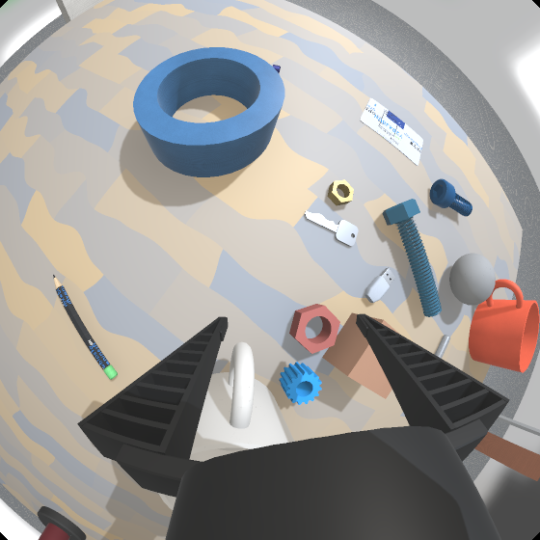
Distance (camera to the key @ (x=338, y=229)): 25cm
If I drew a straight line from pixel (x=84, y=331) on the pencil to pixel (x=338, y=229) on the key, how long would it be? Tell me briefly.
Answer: 30cm
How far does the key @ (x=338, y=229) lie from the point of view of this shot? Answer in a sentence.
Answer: It's 25cm away.
